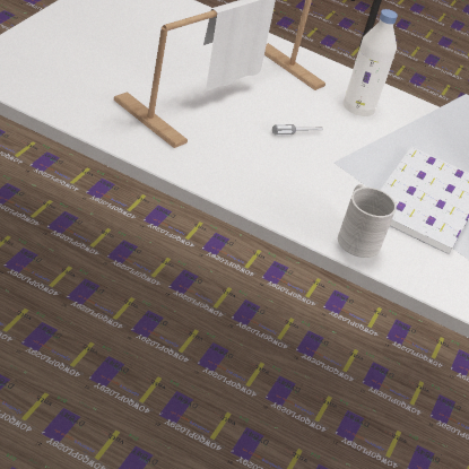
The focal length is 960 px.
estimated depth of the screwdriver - 1.7 m
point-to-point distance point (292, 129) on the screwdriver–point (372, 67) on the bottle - 0.2 m
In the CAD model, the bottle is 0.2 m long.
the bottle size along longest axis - 0.2 m
